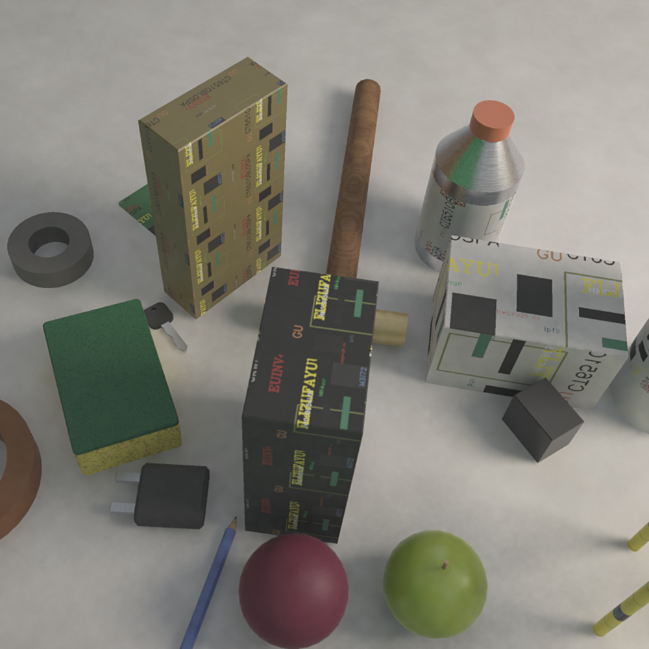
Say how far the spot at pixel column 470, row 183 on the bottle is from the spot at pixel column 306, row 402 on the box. 0.258 m.
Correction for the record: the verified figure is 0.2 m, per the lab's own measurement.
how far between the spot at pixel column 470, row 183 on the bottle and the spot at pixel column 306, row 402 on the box 0.2 m.
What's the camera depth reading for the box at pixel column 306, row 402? 0.328 m.
